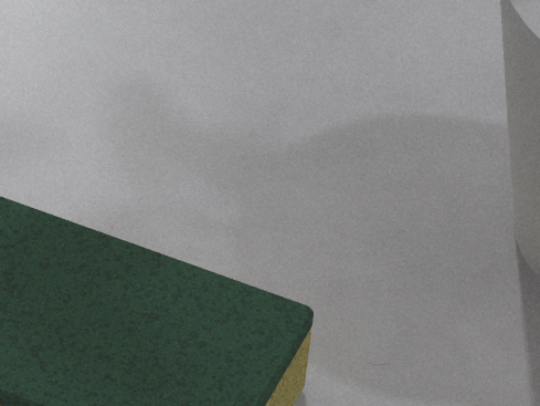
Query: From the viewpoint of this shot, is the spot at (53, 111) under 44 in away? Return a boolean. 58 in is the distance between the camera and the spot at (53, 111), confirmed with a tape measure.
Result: false
